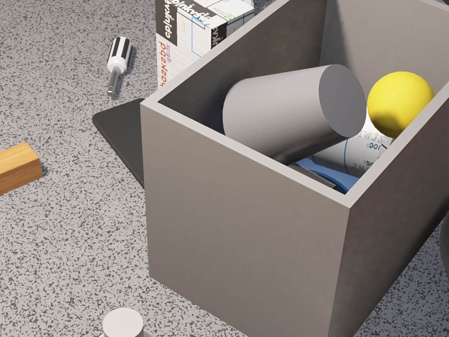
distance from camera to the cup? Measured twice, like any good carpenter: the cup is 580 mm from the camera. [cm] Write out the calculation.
Distance ~ 58.0 cm (as stated)
No estimate is needed, so the answer is 58.0 cm.
